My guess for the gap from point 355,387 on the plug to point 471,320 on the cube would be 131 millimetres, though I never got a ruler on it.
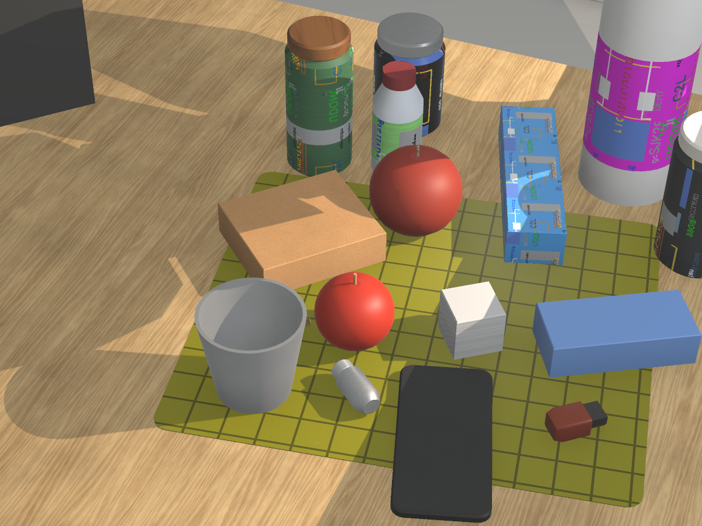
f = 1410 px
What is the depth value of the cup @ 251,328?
1113 millimetres.
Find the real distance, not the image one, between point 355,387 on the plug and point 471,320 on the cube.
108 millimetres.
